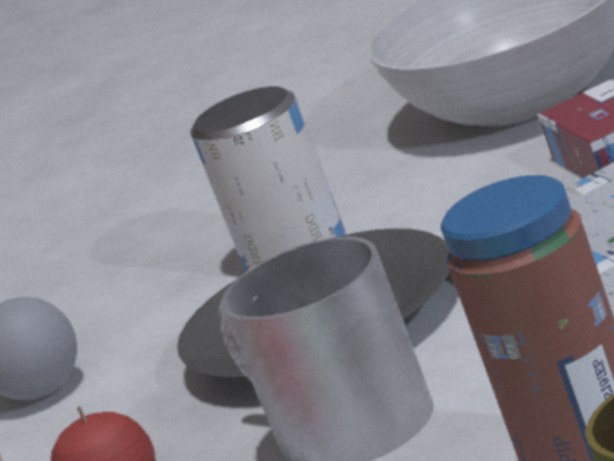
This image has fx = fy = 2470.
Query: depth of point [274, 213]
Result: approx. 1.62 m
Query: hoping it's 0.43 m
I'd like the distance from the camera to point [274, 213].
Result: approx. 1.62 m
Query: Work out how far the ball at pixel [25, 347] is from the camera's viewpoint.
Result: approx. 1.56 m
